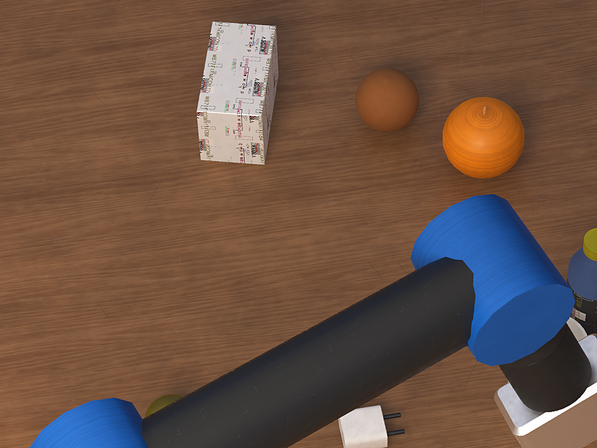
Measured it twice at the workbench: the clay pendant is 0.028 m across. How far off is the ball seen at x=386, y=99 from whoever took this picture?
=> Roughly 2.76 m.
